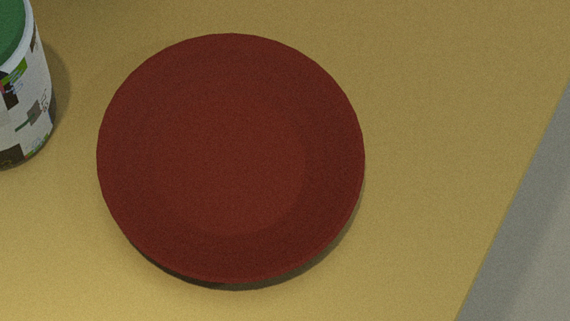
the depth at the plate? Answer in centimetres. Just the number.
81
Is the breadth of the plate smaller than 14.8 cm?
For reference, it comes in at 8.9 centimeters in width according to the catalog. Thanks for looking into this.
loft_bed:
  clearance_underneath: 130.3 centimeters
Yes.
